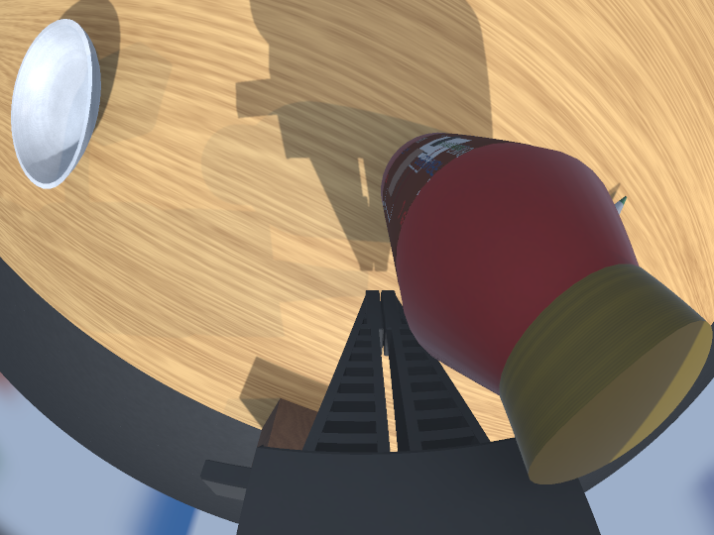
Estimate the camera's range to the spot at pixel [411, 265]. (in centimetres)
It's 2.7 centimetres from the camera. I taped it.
2.7 centimetres
